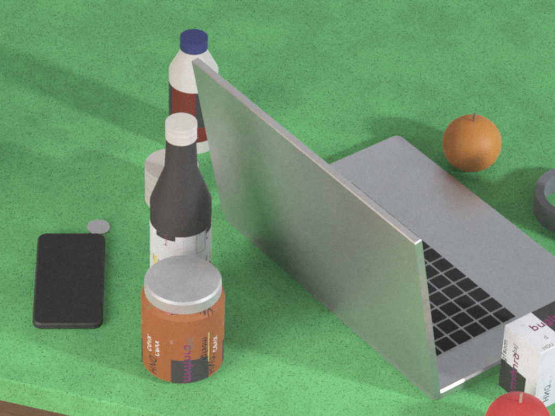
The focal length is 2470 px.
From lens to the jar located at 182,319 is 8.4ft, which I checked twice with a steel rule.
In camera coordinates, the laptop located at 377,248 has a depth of 8.3ft.
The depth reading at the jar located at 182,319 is 8.4ft.
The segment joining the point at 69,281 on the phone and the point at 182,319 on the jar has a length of 0.7ft.
